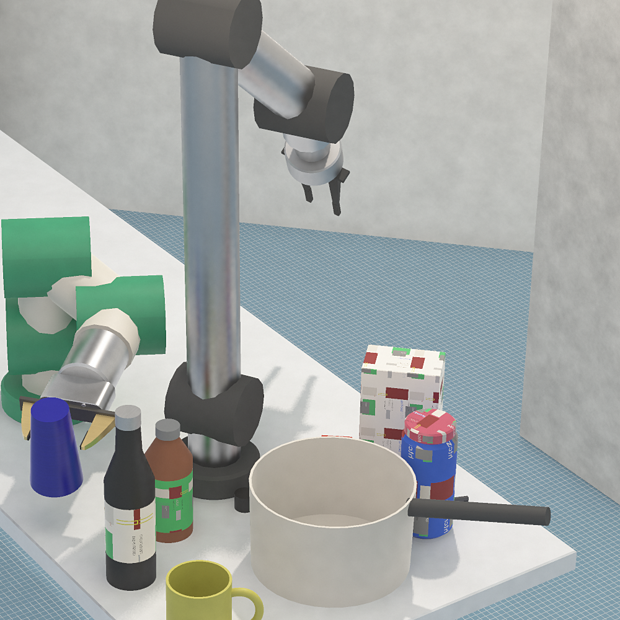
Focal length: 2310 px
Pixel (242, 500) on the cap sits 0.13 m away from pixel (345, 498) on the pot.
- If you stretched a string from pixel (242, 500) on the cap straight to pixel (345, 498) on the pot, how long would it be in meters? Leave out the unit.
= 0.13
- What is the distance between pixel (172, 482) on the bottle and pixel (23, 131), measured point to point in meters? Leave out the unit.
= 2.55
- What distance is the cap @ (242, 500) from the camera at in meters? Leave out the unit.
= 2.9
